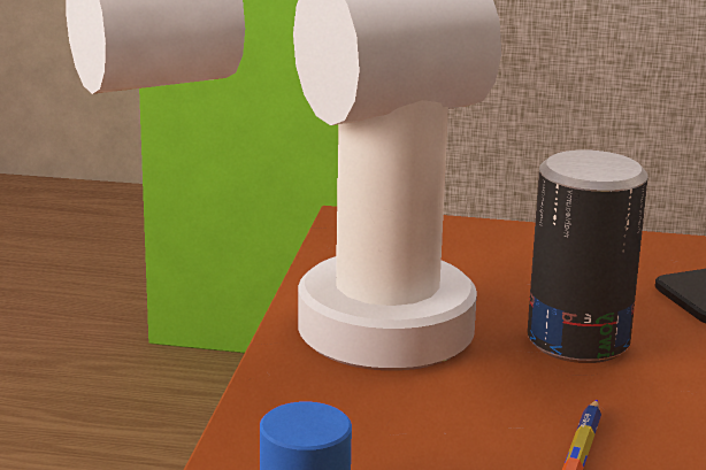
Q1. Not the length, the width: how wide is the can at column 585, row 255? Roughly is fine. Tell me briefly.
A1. I'd put it at 6 cm.

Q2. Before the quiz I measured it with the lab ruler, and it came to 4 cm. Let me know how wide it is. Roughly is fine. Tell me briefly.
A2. 4 cm

